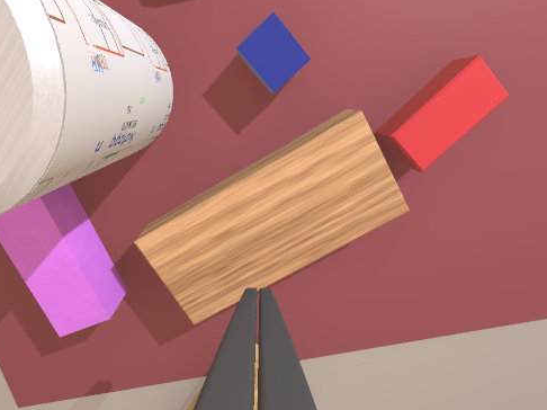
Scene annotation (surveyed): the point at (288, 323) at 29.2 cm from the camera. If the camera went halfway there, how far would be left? 14.6 cm
